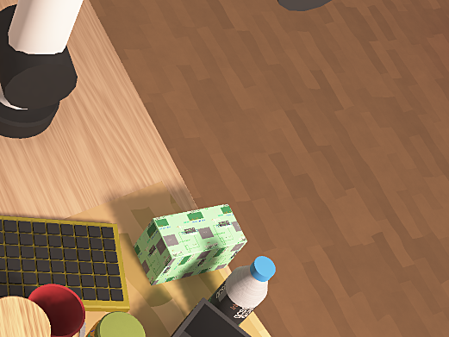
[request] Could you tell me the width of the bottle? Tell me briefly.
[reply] Close to 0.05 m.
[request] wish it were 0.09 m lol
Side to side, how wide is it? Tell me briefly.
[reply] 0.05 m, roughly.
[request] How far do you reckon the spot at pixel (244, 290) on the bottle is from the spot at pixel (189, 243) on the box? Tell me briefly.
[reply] About 0.11 m, straight-line.
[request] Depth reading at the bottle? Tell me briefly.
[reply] The camera is 1.31 m from the bottle.
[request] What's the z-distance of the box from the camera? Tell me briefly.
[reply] It's roughly 1.37 m from the lens.
